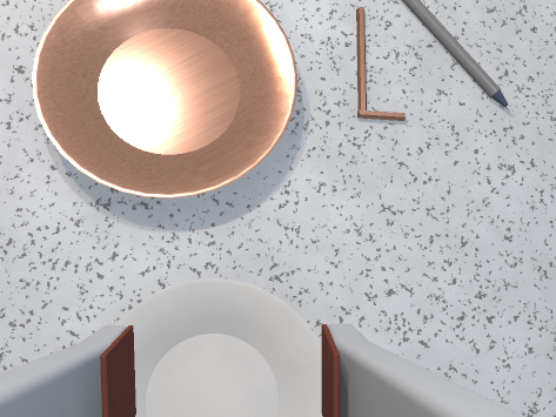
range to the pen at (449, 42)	42.7 cm.
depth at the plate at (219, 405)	33.4 cm.
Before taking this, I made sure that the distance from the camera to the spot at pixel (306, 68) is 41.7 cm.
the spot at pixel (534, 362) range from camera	36.8 cm.
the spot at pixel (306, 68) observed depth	41.7 cm.
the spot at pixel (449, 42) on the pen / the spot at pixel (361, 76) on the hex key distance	7.1 cm.
